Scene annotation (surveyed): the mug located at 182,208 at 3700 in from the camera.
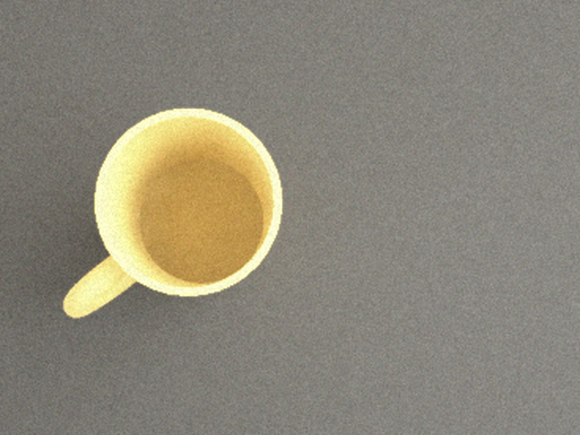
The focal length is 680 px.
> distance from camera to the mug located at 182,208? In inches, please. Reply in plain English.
About 14 in, going by the photo. Is 3700 in a typo?
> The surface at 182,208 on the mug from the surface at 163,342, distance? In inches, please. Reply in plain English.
Estimated: 2.8 in.
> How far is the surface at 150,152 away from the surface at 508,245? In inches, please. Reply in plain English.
Approximately 7.7 in.
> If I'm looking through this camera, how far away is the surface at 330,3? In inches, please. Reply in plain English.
The depth is 14.7 in.
